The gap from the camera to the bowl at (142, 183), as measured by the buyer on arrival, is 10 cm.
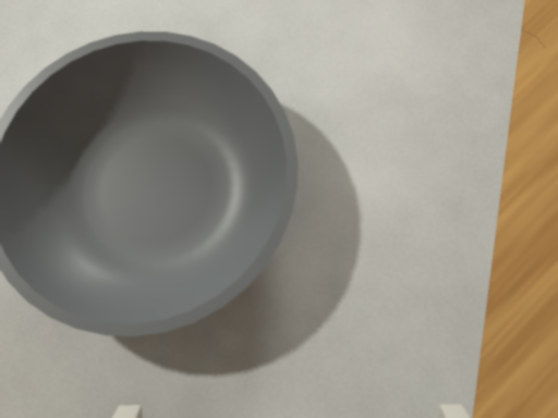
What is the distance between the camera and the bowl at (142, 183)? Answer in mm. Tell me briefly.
The depth is 100 millimeters.
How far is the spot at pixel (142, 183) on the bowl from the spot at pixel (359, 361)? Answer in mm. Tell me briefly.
60 millimeters
